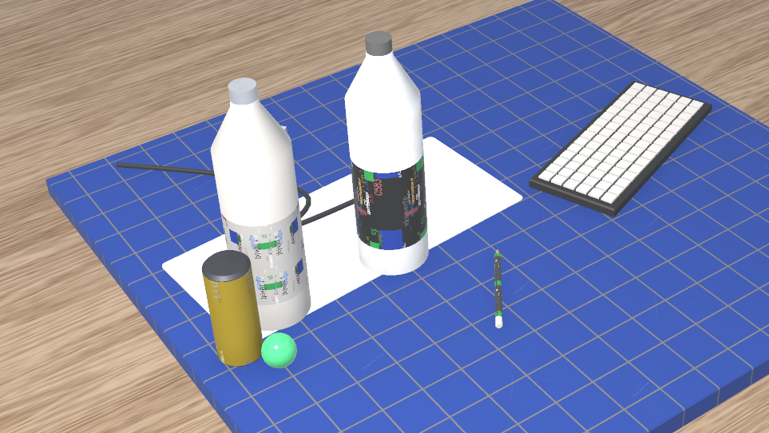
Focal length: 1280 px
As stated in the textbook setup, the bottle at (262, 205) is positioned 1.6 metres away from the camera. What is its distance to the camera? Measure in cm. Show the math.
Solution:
Depth ≈ 160.0 cm (your figure)
So the depth is 160.0 cm.
